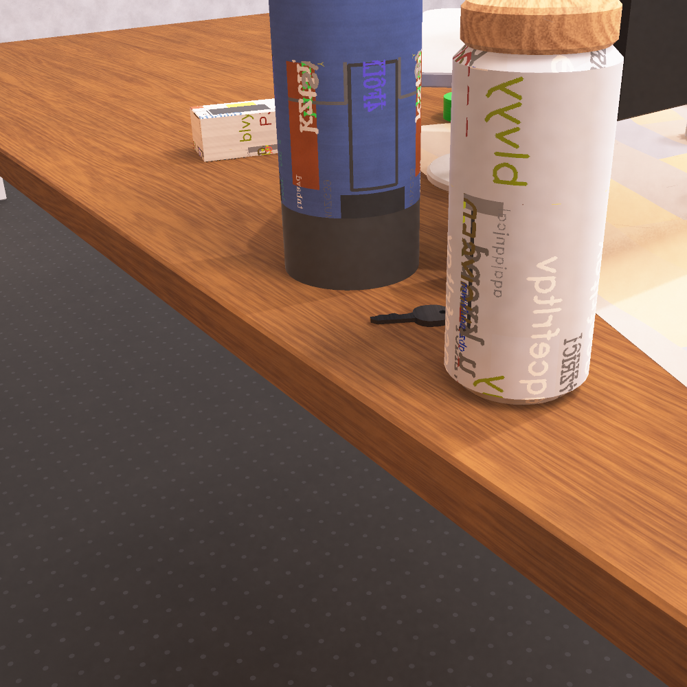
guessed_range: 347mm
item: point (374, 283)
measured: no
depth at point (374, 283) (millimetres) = 474
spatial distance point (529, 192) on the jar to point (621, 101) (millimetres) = 100
